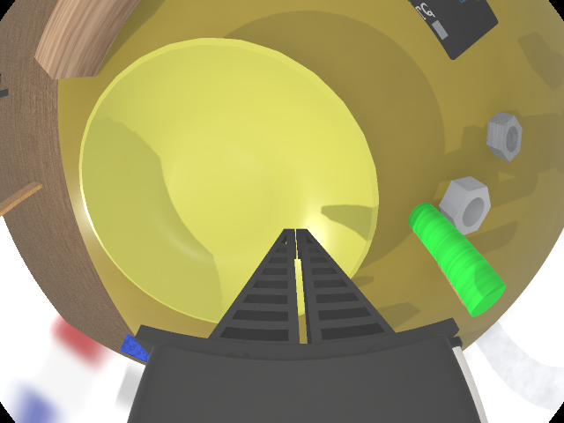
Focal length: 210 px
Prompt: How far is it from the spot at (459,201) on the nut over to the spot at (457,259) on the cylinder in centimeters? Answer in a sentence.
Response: Going straight from the spot at (459,201) on the nut to the spot at (457,259) on the cylinder covers 5 cm.

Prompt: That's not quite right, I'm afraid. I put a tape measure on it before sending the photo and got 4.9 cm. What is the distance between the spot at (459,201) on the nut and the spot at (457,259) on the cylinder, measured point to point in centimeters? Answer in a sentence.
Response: Measured point to point, the spot at (459,201) on the nut and the spot at (457,259) on the cylinder are 4.9 cm apart.

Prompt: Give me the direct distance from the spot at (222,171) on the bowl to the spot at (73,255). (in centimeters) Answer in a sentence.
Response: Measured point to point, the spot at (222,171) on the bowl and the spot at (73,255) are 232.8 cm apart.

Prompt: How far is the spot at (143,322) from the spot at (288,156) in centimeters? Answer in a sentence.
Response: A string stretched from the spot at (143,322) to the spot at (288,156) would measure 29.7 cm.

